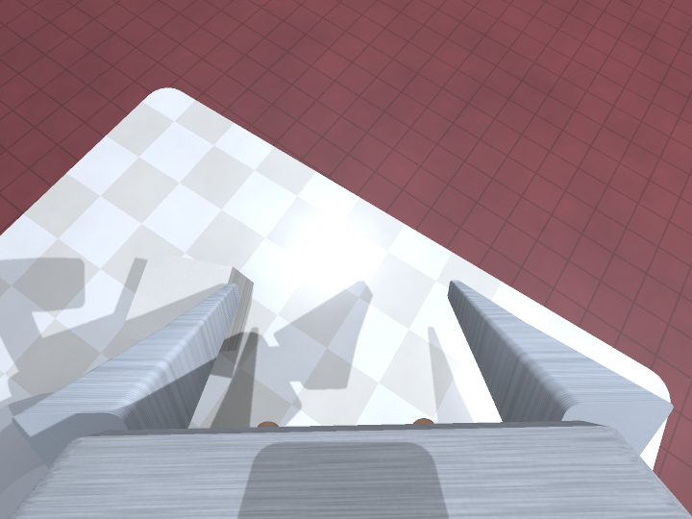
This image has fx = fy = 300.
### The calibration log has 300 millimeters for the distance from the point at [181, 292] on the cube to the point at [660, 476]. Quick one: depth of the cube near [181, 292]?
155 millimeters

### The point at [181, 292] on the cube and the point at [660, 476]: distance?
300 millimeters

